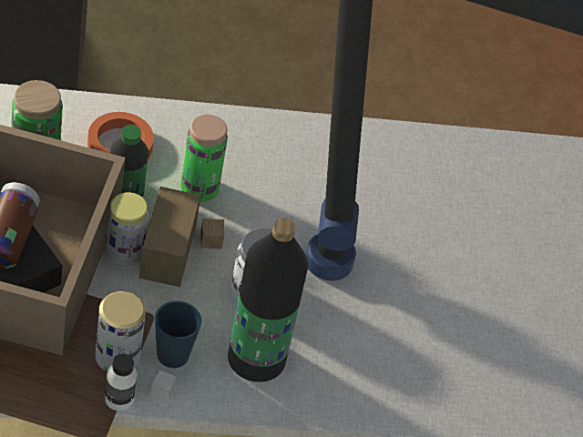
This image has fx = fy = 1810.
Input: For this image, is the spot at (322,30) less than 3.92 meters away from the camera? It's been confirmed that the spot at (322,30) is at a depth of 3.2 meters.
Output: yes
